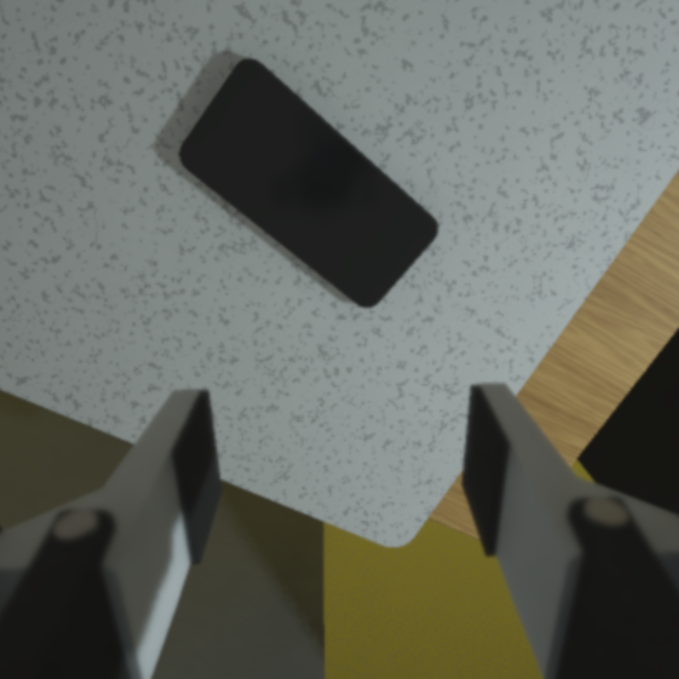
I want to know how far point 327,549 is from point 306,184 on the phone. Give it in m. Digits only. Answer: 1.238
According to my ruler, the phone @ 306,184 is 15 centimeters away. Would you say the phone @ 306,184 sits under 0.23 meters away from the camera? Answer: Yes.
